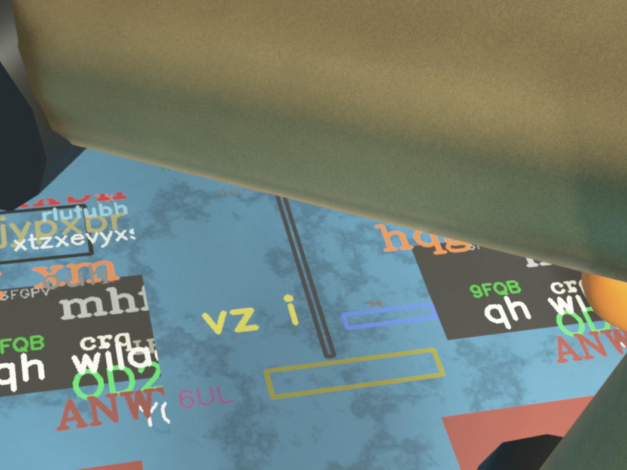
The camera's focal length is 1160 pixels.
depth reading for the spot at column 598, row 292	27.5 inches.
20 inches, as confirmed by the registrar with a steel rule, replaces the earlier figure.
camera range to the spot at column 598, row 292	20 inches.
